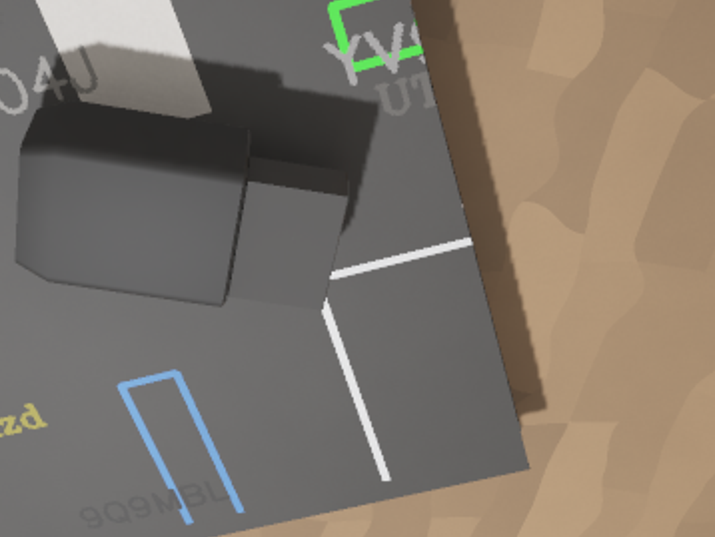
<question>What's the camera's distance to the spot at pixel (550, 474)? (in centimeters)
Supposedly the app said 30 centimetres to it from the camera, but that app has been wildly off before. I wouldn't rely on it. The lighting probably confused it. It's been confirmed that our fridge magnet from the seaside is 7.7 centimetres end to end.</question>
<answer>Around 27.4 centimetres</answer>
